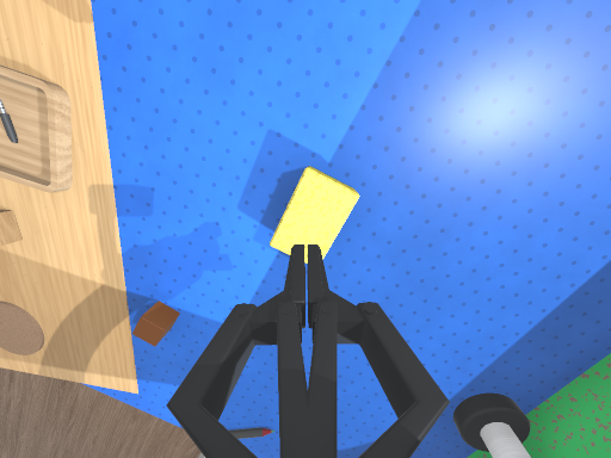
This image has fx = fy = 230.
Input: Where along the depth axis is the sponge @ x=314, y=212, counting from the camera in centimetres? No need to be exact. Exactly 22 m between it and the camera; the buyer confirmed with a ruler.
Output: About 22 centimeters, going by the photo. Is 22 m a typo?
